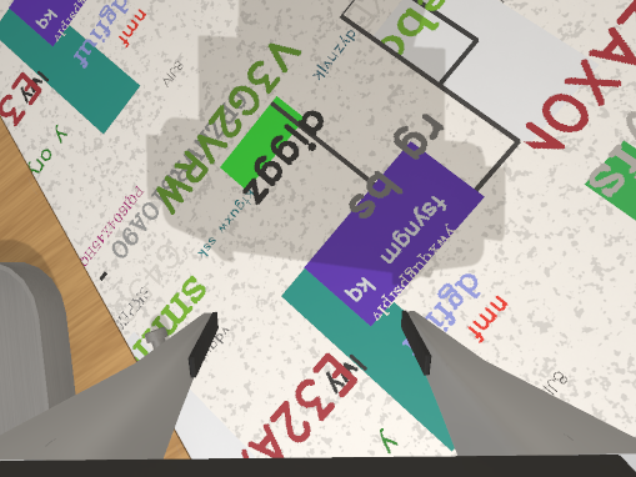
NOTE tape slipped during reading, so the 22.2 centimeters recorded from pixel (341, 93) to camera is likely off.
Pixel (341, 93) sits 16.4 centimeters from the camera.
